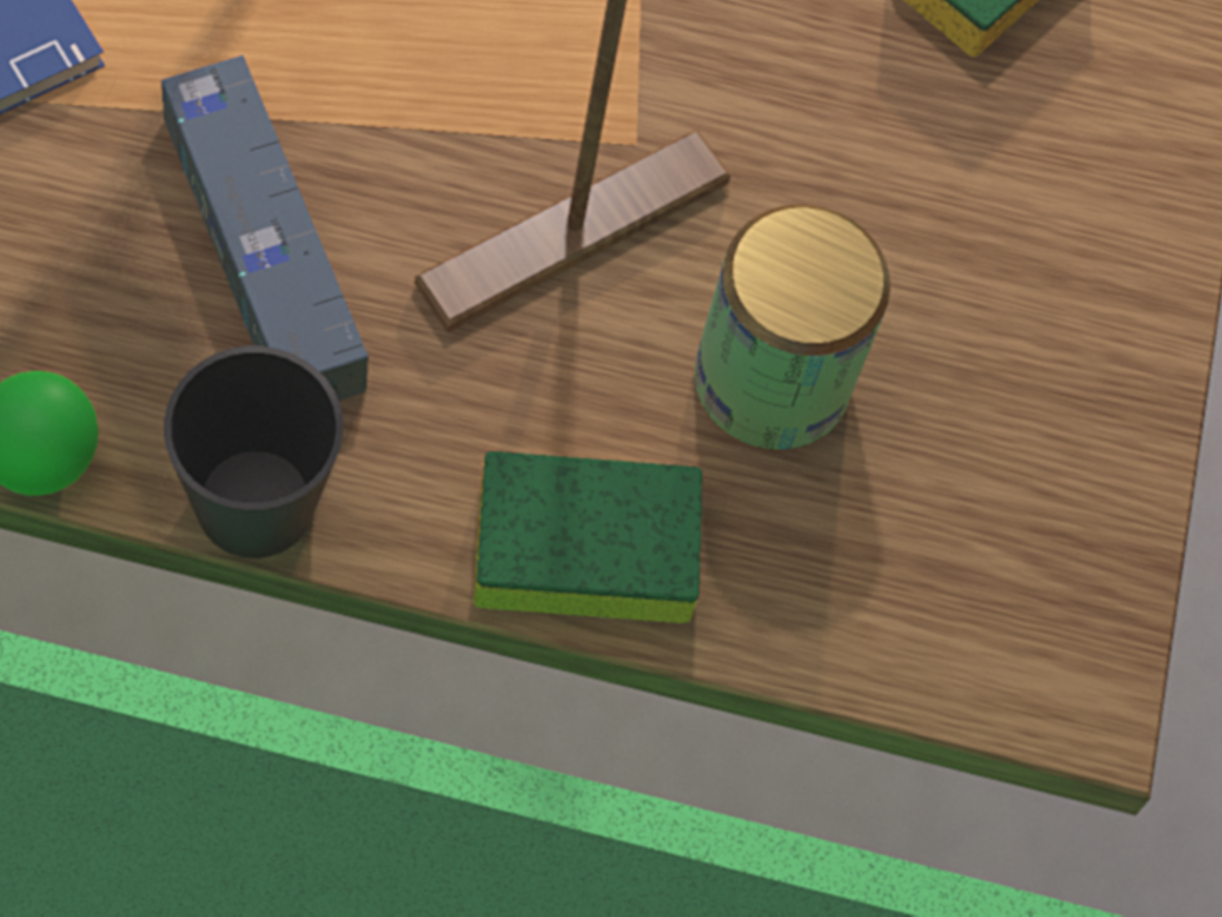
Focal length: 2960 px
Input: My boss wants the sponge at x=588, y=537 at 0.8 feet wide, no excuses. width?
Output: 0.2 feet
